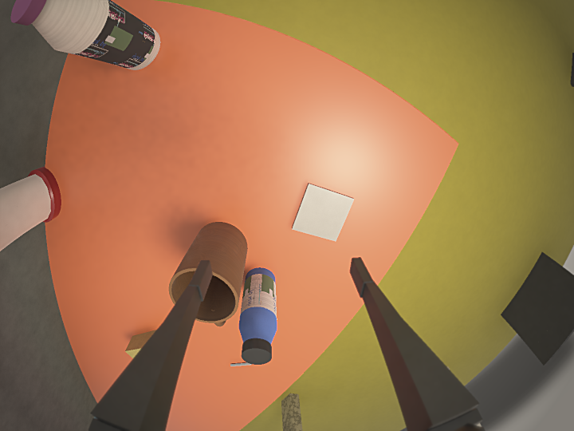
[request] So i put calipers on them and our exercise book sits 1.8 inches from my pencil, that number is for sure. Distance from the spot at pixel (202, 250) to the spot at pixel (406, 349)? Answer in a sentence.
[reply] It's about 7.9 inches.
